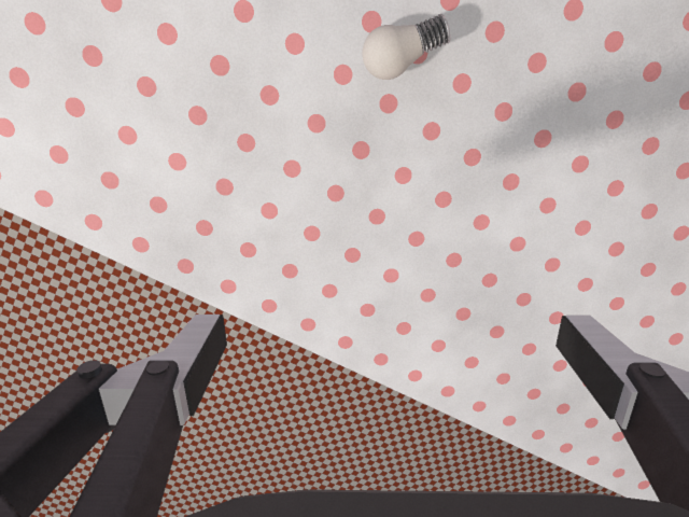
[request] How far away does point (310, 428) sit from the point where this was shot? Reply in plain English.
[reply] Its depth is about 112.5 centimetres.
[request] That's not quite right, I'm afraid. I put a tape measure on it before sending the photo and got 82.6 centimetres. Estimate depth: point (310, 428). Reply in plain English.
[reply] You said it's 82.6 centimetres.
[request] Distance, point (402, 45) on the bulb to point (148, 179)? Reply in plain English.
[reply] 9.5 centimetres
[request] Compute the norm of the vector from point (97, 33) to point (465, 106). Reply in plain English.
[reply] 11.8 centimetres
